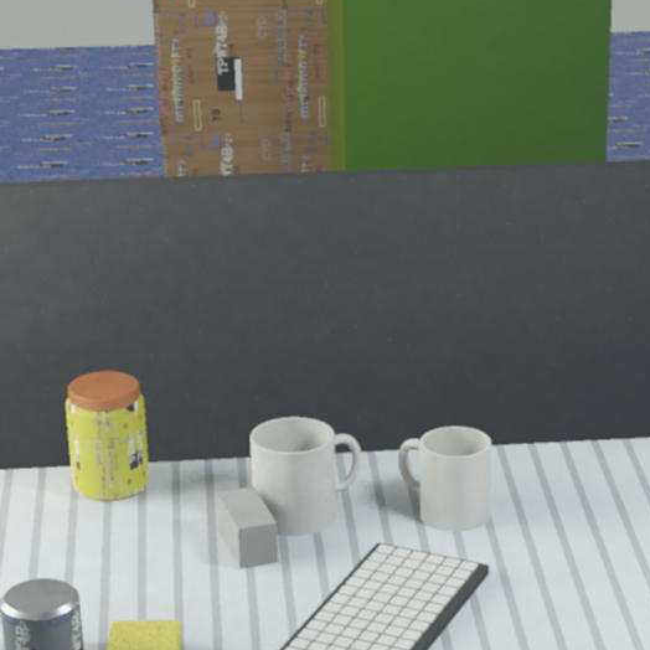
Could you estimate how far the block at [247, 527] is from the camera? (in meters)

approximately 2.35 m

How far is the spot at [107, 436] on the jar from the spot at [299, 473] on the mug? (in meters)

approximately 0.23 m

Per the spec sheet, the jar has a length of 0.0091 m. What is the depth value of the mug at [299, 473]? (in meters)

approximately 2.4 m

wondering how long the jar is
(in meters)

0.0091 m can't be right. It looks like about 0.14 m.

